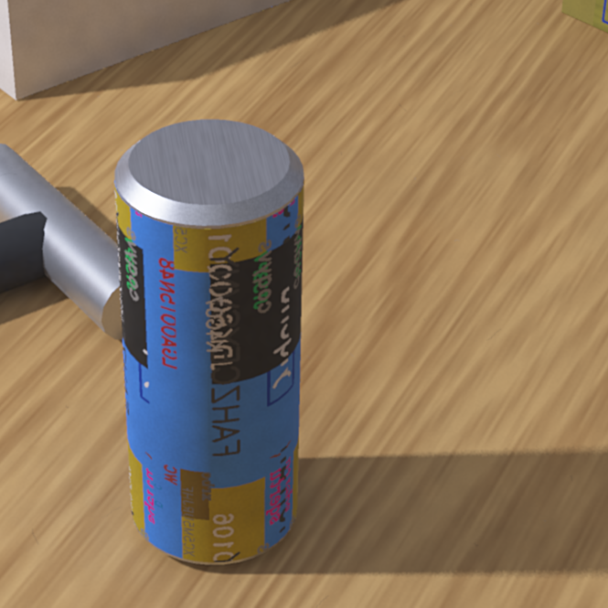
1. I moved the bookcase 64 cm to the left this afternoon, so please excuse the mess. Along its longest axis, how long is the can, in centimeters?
about 14 cm
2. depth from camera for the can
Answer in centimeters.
about 51 cm
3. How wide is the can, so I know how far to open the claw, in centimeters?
about 5 cm
